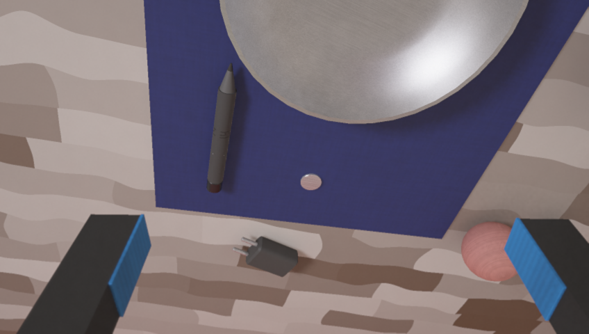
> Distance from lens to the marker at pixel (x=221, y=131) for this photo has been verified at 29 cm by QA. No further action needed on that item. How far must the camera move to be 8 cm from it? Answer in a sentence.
That comes to 21 cm.
